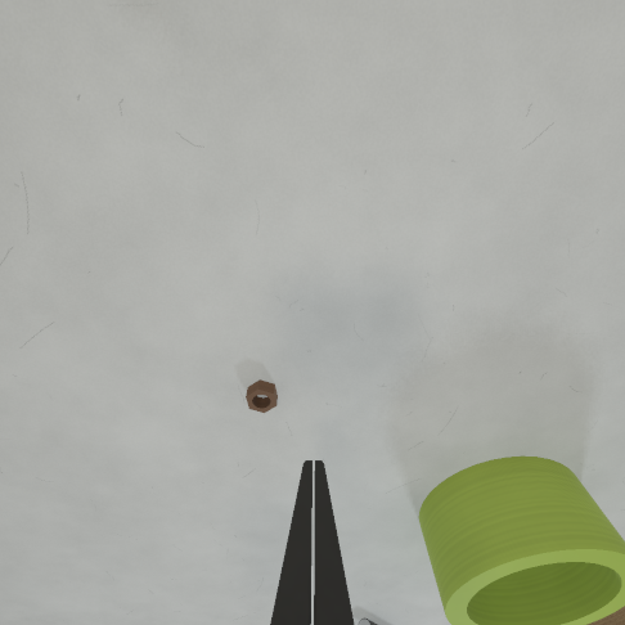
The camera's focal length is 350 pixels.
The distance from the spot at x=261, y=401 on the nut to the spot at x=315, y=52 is 13.5 centimeters.
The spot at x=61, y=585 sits 25.2 centimeters from the camera.
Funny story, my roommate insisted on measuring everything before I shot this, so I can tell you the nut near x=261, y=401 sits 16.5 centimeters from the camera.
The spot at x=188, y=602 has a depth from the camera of 27 centimeters.
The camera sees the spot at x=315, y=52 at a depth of 10.2 centimeters.
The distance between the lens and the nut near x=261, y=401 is 16.5 centimeters.
